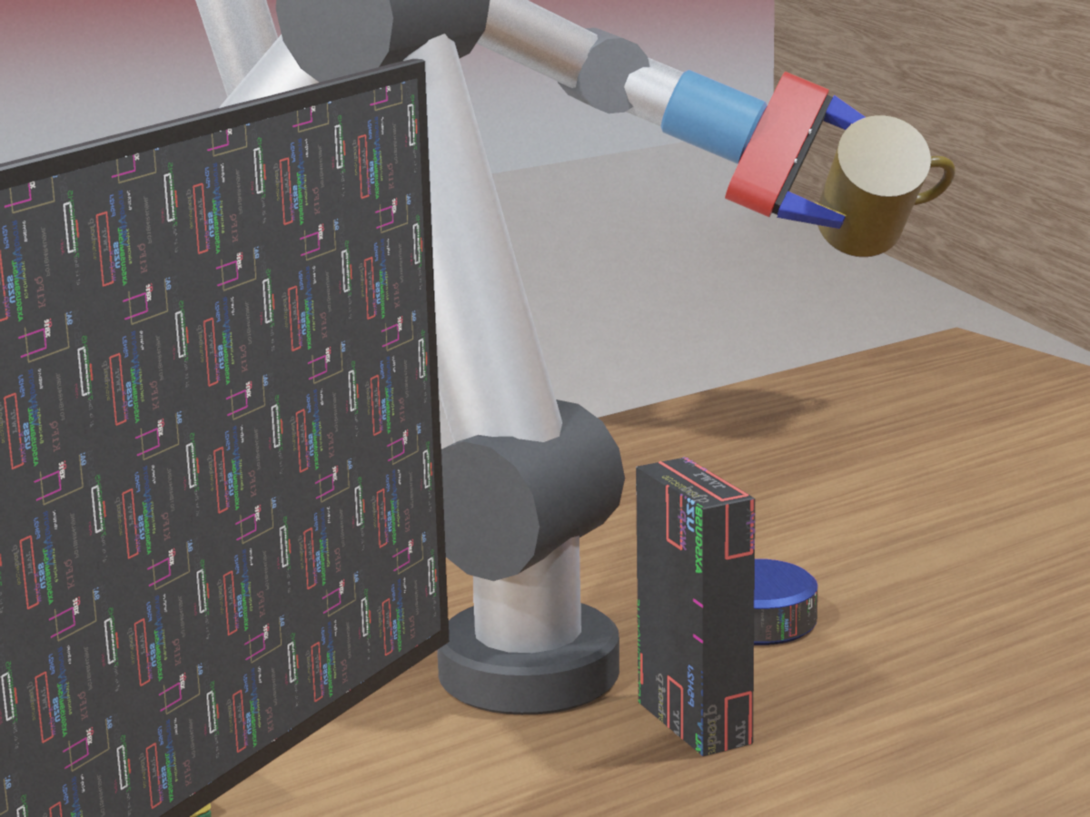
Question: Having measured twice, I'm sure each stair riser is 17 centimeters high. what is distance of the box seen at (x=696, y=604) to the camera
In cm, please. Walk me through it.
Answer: True span ≈ 18.3 cm
Opposite edges: (695, 463), (695, 750)
Apparent span = 750 − 463 = 287 px
Focal length ≈ 2080 px
Distance = focal length × true span ÷ apparent span = 2080 × 18.3 ÷ 287 = 132.6 cm
